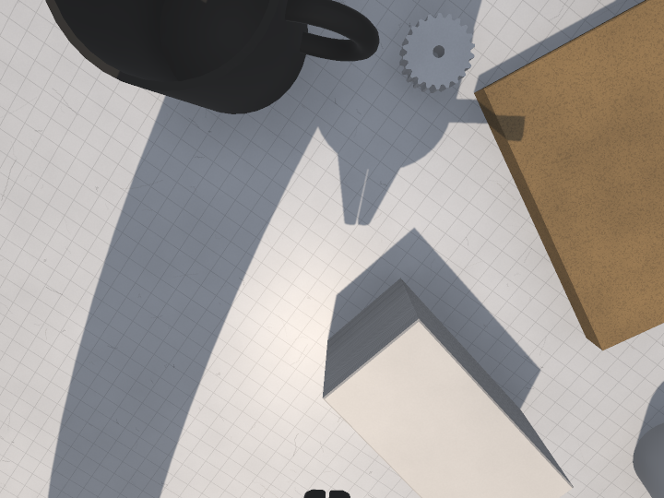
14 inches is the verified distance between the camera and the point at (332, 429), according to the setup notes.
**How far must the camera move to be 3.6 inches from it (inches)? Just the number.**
10.4

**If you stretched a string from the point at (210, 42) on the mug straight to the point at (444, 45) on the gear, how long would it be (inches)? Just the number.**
5.7

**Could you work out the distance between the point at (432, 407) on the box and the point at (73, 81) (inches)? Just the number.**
12

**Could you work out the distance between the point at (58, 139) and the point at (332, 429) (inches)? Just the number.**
11.1

